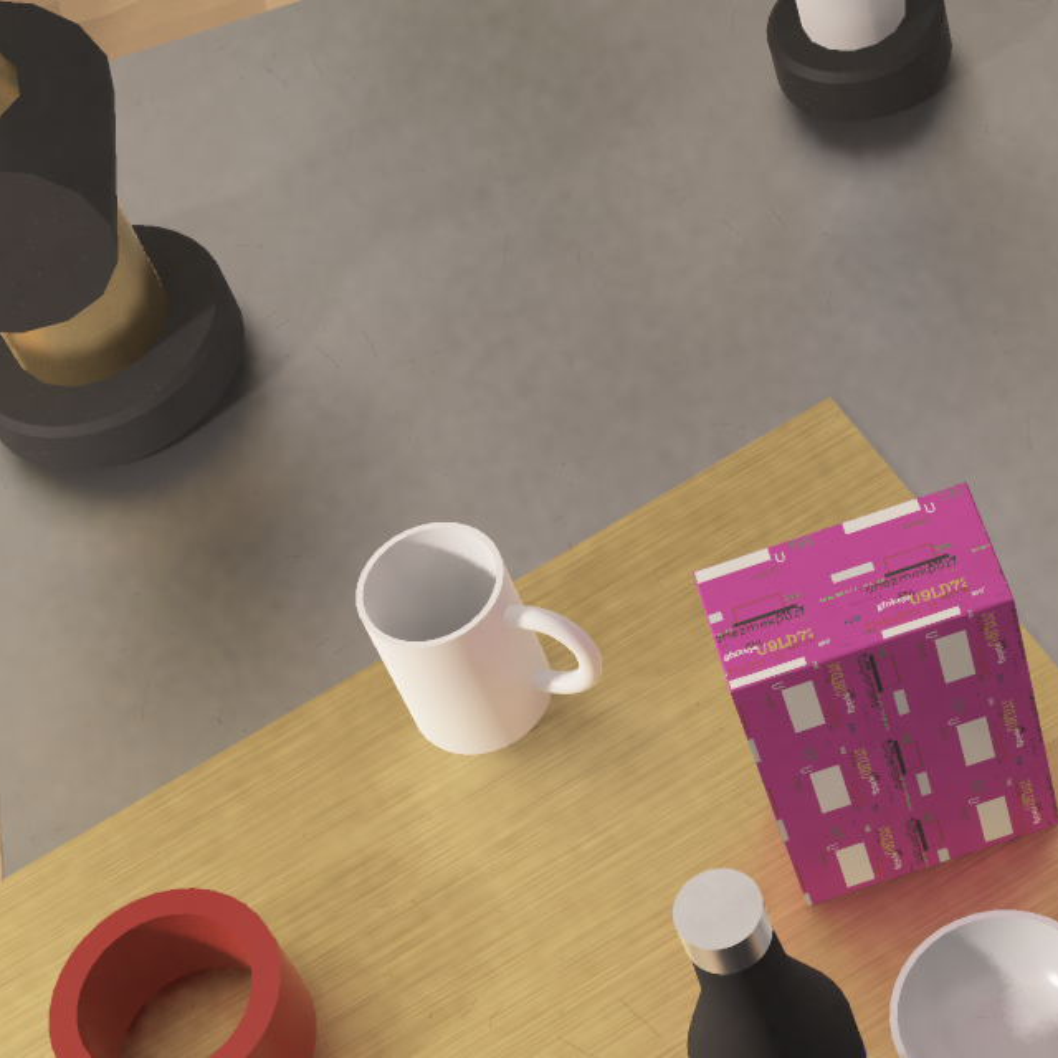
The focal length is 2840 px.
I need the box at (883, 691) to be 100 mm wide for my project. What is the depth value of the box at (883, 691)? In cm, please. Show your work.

Physical size ≈ 11.0 cm
Endpoints: (748, 740), (1024, 648)
Size in the image = √((1024 - 748)² + (740 - 648)²) = 291 px
Depth = focal length · physical size / size in the image = 2840 · 11.0 / 291 = 107.4 cm
